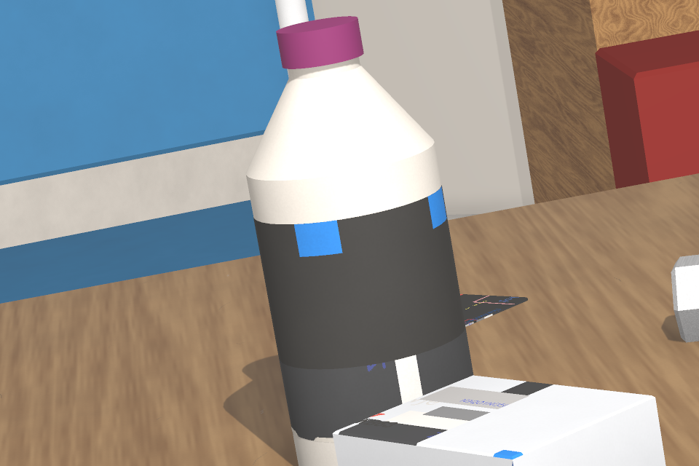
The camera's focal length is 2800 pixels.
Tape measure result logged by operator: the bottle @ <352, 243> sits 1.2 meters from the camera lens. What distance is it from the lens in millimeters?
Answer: 1200 mm
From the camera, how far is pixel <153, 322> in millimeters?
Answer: 1607 mm
